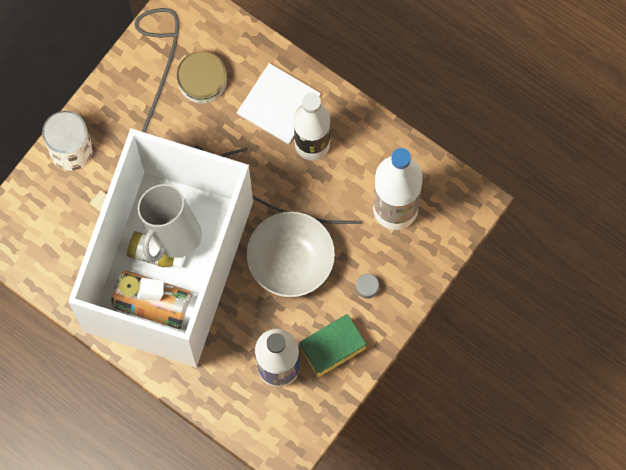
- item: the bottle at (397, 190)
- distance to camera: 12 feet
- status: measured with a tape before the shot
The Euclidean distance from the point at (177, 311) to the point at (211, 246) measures 0.5 feet.
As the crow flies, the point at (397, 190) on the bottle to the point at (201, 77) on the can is 1.5 feet.
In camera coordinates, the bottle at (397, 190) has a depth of 12 feet.
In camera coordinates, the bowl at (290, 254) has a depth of 12.6 feet.
